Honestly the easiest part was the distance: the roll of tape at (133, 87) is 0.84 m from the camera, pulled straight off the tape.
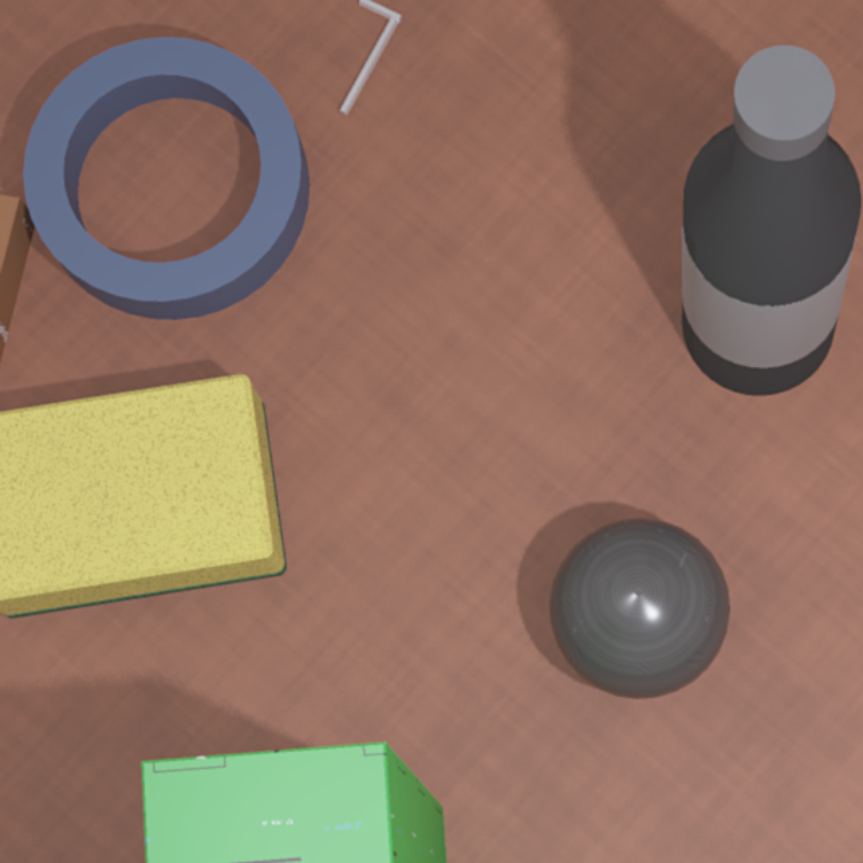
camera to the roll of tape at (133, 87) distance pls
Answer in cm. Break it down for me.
Distance ~ 84.0 cm, as given
There's nothing to calculate: the depth is 84.0 cm.
